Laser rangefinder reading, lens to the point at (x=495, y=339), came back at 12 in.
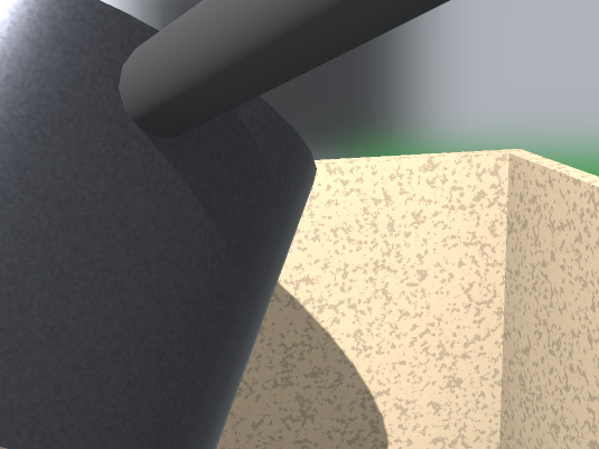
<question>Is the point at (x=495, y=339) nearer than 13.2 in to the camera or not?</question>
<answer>yes</answer>
